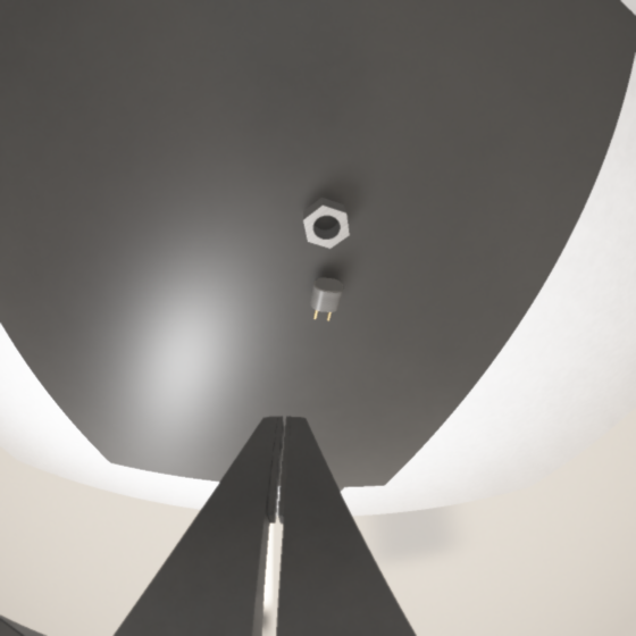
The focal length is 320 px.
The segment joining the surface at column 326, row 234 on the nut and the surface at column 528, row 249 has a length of 8 inches.
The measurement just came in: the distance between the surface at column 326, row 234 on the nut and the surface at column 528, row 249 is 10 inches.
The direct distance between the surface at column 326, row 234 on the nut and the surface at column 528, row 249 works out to 10 inches.
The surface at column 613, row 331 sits 70.9 inches from the camera.
